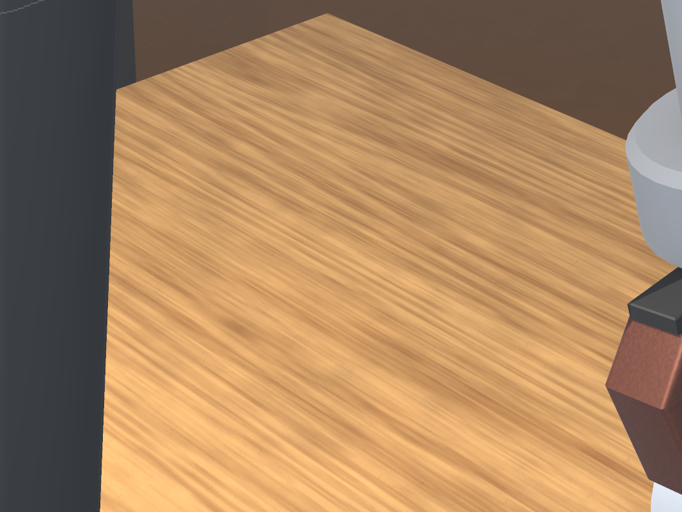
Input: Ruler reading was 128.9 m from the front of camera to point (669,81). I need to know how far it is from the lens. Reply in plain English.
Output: That 128.9 m doesn't fit this picture. I'd estimate 128.9 inches.
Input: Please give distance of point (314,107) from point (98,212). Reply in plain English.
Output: About 35.4 inches apart.
